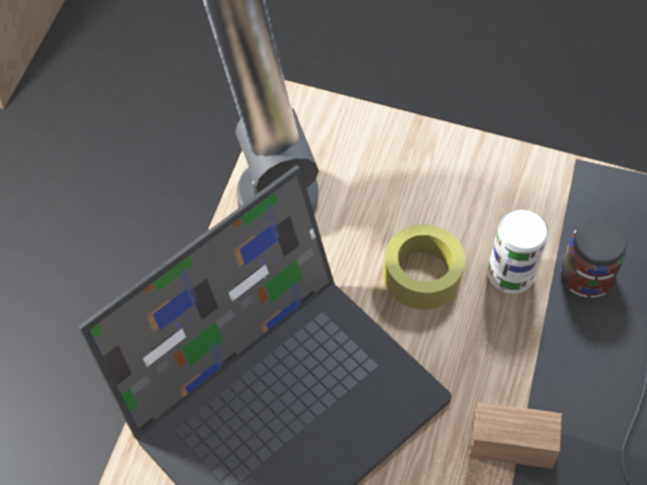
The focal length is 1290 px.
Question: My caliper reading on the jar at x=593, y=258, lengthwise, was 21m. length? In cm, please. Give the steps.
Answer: 21m can't be right, so I'll go by the picture.
Depth ≈ 176.6 cm
Opposite edges: (578, 293), (609, 220)
Size in the image = √((609 - 578)² + (293 - 220)²) = 79 px
True size = depth · size in the image / focal length = 176.6 · 79 / 1290 = 10.8 cm
